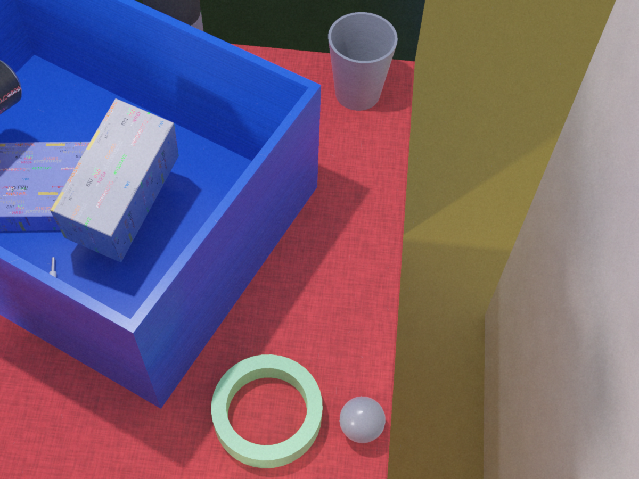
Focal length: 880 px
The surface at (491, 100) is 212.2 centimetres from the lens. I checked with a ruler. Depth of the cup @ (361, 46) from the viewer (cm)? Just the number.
112.7
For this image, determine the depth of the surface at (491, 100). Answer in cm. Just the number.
212.2
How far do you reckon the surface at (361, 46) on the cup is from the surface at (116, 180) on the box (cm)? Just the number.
38.2
